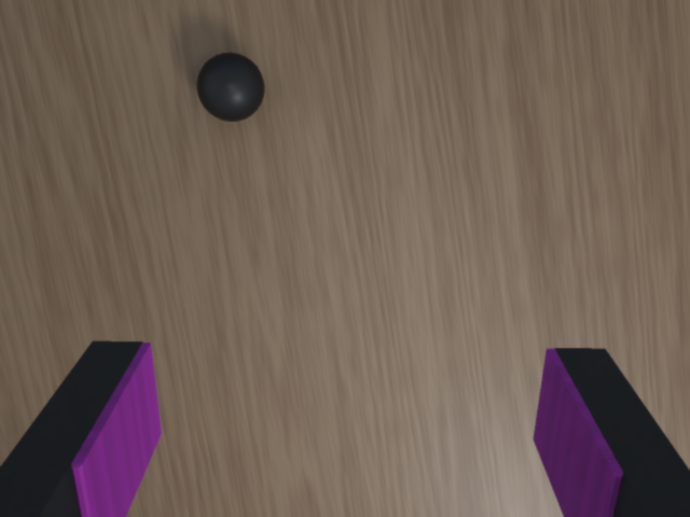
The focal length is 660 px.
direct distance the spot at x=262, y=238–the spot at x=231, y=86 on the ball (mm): 100
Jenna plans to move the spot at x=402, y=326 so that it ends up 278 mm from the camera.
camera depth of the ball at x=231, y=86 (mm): 371
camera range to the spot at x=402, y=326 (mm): 439
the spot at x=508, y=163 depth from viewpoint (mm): 430
